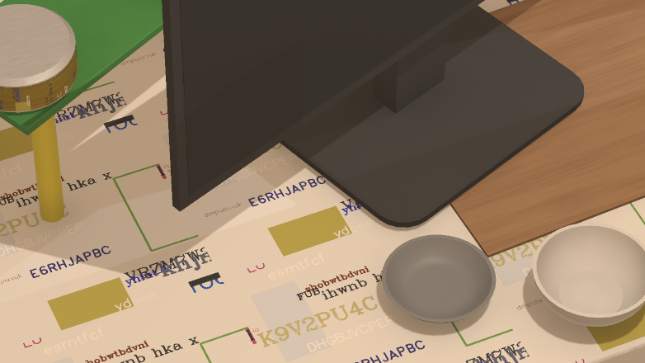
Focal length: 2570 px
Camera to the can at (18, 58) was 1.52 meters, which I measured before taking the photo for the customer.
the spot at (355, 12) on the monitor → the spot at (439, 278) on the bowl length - 0.17 meters
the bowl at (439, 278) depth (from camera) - 1.57 meters
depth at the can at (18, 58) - 1.52 meters
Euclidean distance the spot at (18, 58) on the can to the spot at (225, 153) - 0.13 meters
